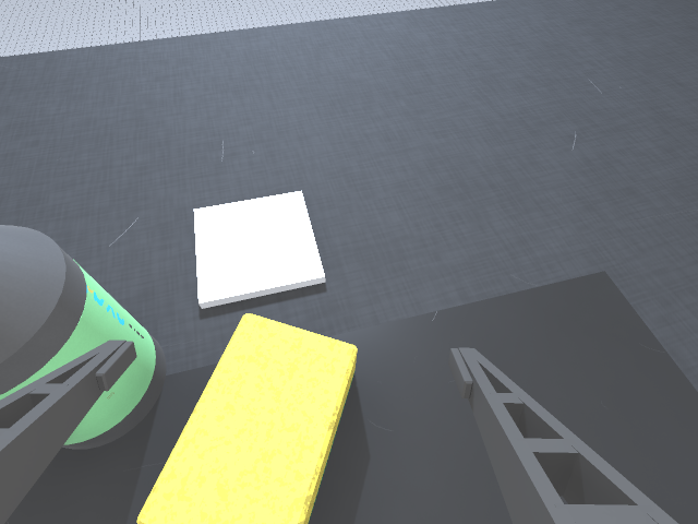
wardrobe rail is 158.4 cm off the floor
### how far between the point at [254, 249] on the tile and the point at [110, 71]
About 28.7 cm.

